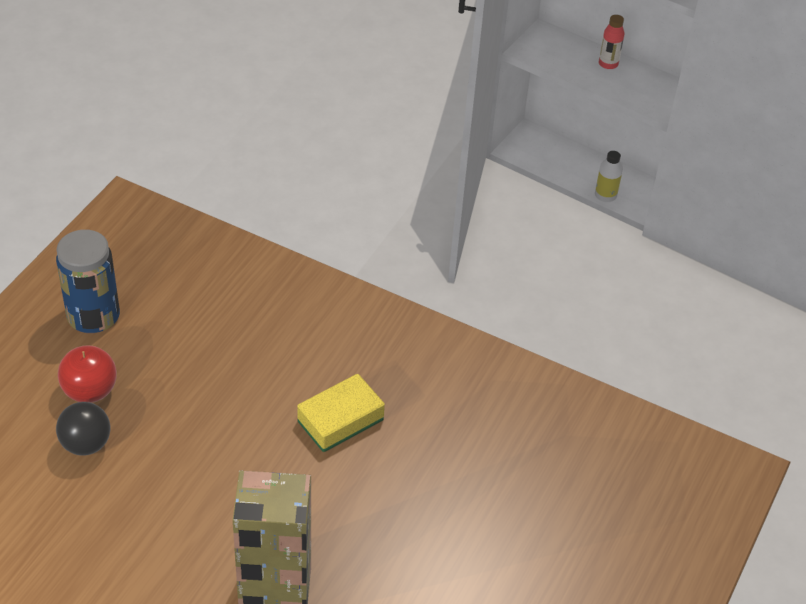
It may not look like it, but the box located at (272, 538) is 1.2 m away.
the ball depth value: 1.4 m
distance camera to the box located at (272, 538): 1.2 m
